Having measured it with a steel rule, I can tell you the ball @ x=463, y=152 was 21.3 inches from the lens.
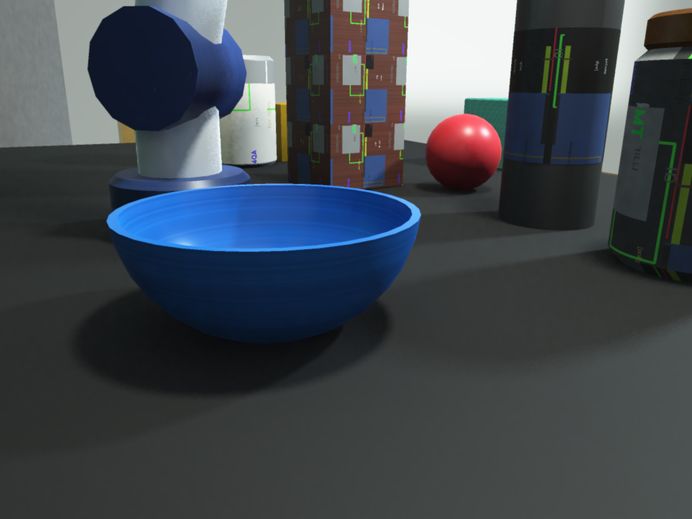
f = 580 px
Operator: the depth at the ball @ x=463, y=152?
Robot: 21.3 inches.
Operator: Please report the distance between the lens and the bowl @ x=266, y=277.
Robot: Around 7.6 inches.
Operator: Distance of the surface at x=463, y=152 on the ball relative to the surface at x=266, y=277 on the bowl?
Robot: Around 15.3 inches.
